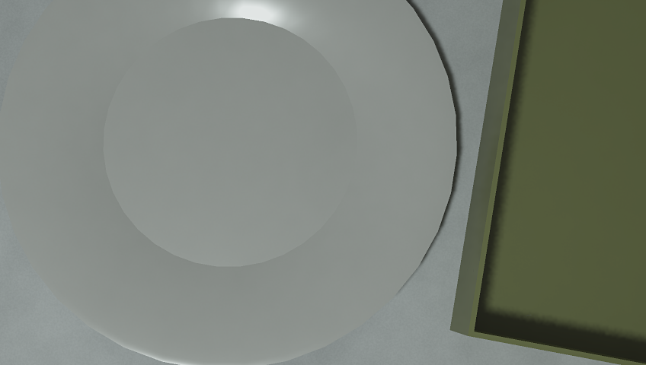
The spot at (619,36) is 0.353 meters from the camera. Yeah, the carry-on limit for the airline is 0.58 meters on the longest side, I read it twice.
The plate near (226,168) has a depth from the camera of 0.343 meters.
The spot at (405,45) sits 0.342 meters from the camera.
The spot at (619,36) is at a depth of 0.353 meters.
